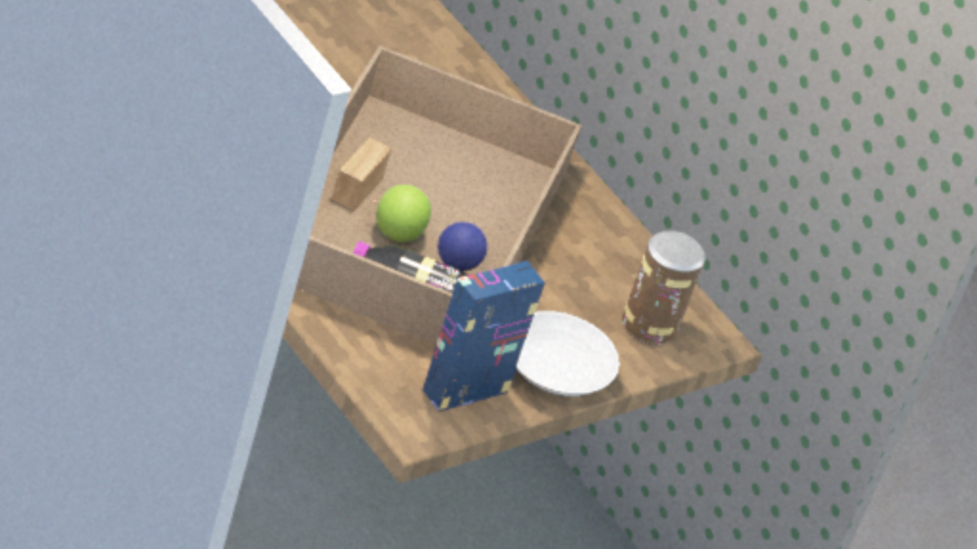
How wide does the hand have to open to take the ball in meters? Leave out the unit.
0.06

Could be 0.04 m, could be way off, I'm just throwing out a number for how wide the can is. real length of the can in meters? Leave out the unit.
0.13

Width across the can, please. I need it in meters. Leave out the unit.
0.06

